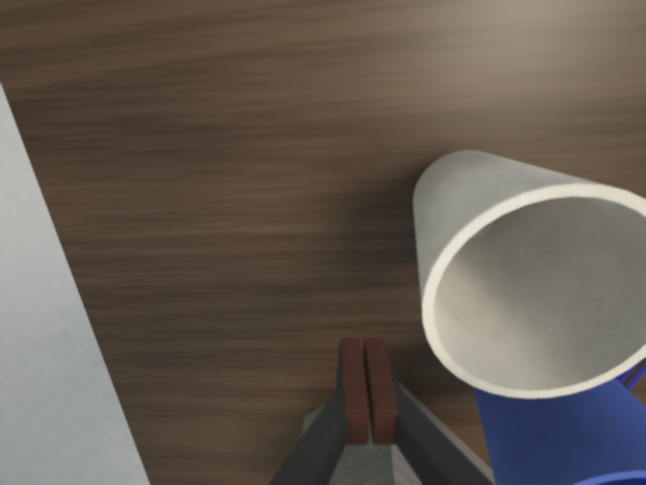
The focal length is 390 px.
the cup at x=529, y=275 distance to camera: 15cm
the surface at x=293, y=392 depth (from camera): 25cm
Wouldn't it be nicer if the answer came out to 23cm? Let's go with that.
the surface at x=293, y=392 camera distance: 25cm
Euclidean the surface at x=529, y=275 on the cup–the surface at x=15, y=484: 41cm
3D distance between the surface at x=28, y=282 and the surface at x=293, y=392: 17cm
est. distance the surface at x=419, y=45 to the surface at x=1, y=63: 19cm
